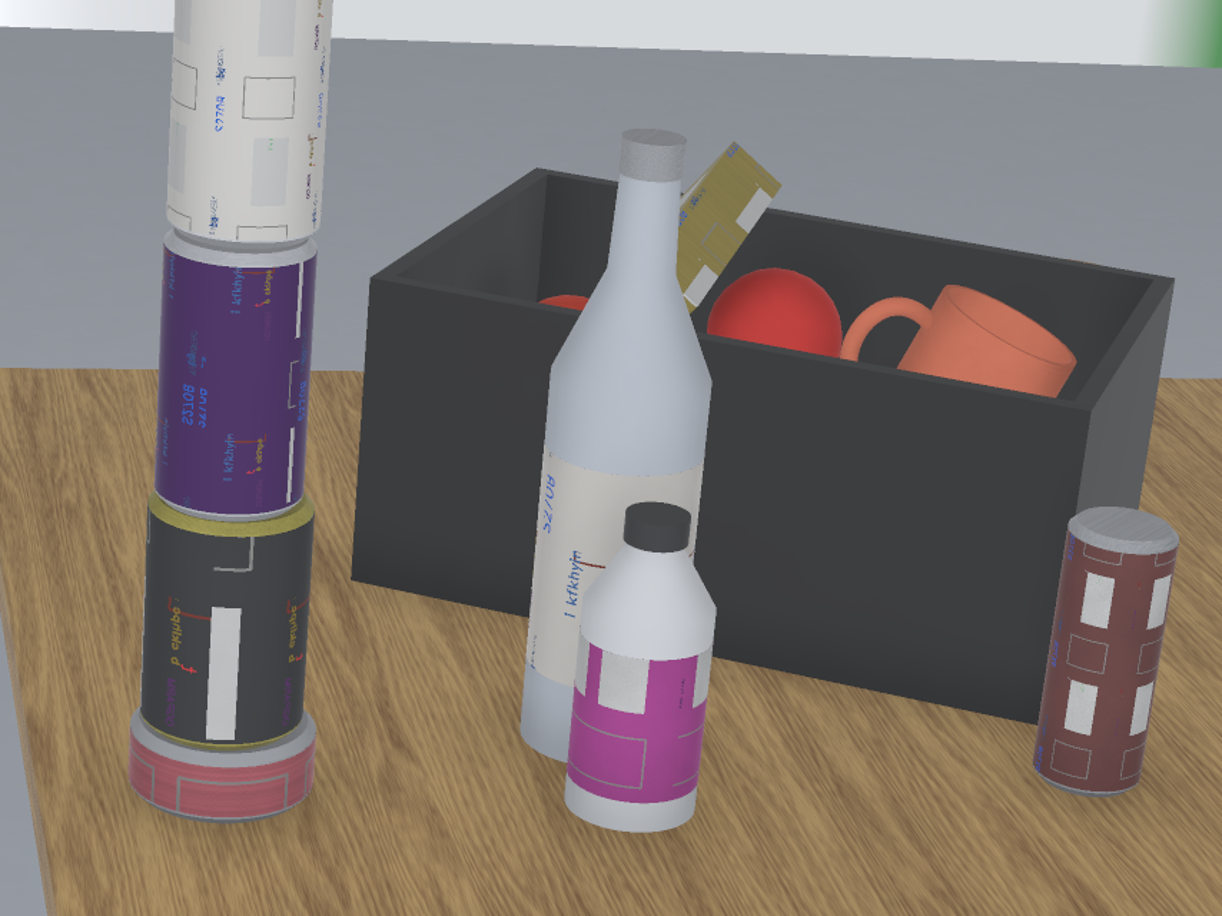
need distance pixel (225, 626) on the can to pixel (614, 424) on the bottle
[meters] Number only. 0.2
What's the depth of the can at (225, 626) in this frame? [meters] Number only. 1.44
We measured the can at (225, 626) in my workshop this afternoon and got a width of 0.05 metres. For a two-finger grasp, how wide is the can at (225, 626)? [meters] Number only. 0.05
